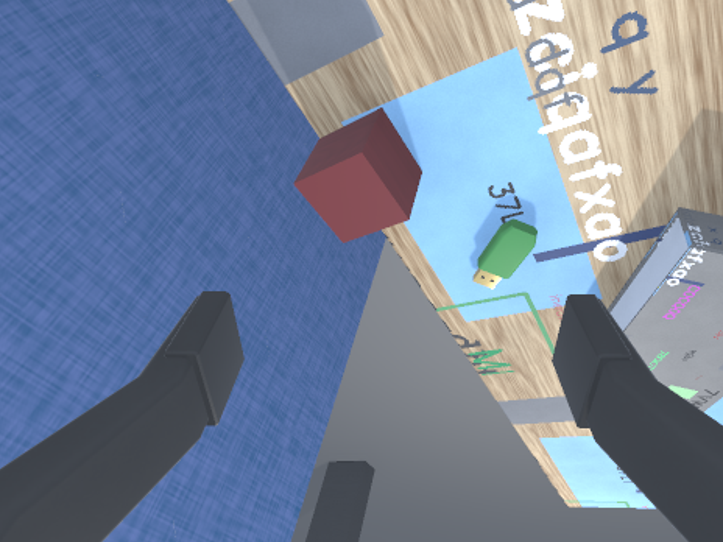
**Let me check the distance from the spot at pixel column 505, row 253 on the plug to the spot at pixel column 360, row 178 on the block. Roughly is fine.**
About 3 in.

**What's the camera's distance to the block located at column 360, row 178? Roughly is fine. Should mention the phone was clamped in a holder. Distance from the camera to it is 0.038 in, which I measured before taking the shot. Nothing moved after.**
0.038 in can't be right. It looks like about 7 in.

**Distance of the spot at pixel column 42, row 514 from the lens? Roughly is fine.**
About 3 in.

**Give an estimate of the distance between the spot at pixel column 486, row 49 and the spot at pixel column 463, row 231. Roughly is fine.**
About 3 in.

